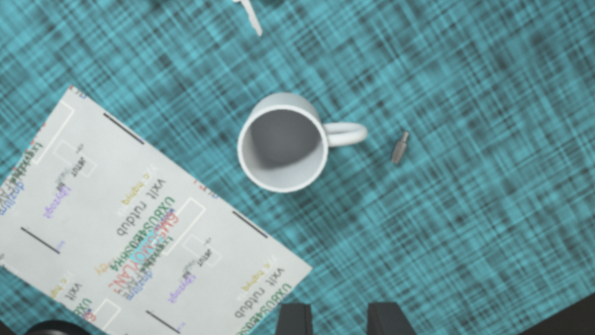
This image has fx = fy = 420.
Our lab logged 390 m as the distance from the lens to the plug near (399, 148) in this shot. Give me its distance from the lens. Roughly 394 mm. The 390 m figure must have the wrong number or unit.
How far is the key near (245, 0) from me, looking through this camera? around 363 mm
